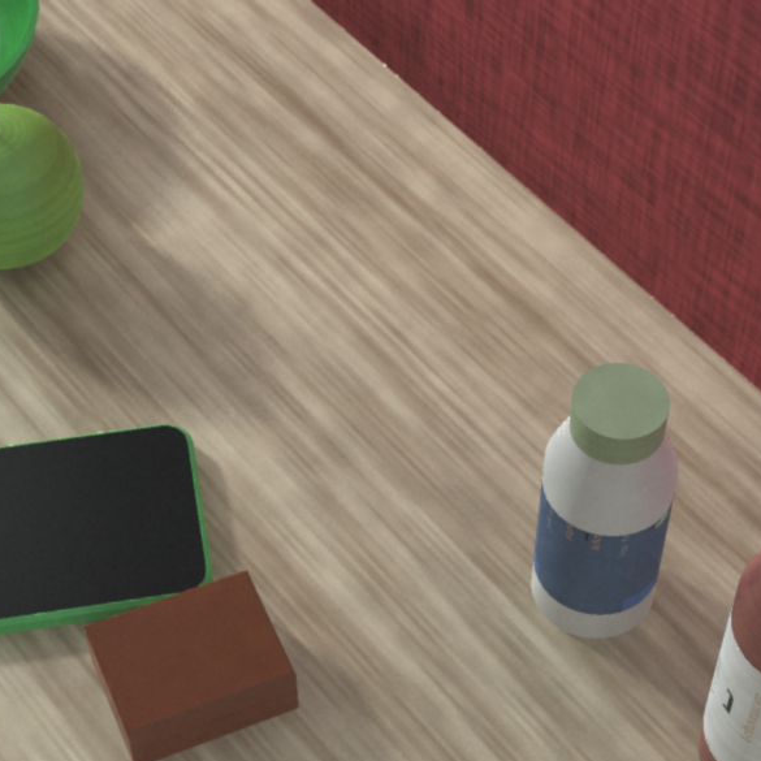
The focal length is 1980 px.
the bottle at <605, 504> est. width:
4.1 cm.
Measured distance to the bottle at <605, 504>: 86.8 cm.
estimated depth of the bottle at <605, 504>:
86.8 cm.
